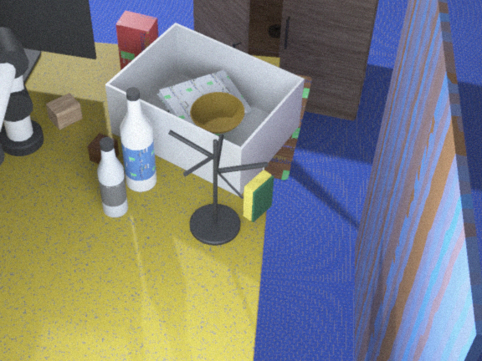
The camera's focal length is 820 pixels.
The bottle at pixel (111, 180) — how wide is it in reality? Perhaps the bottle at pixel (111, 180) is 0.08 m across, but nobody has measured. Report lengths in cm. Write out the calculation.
Depth ~ 189.1 cm
Endpoints: (99, 178), (123, 175)
Apparent size = sqrt((123 - 99)**2 + (178 - 175)**2) = 24 px
Real size = depth * apparent size / focal length = 189.1 * 24 / 820 = 5.5 cm
